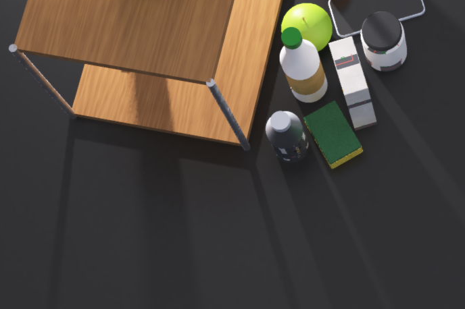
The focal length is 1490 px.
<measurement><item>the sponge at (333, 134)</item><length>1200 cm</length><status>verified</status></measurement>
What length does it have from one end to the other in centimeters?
I think there's been a mix-up: it looks like 10 cm, not 1200 cm.

